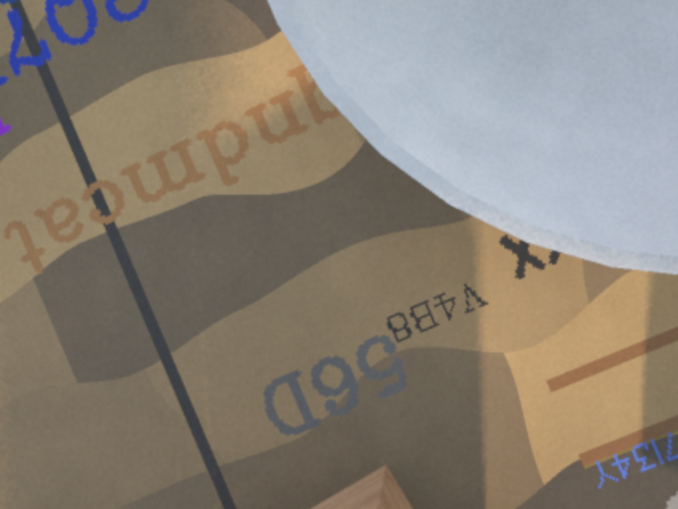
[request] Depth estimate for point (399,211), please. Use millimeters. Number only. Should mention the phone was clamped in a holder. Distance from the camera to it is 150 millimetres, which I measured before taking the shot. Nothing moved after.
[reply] 150
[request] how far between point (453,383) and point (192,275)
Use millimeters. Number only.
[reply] 69
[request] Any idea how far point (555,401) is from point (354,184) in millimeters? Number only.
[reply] 70
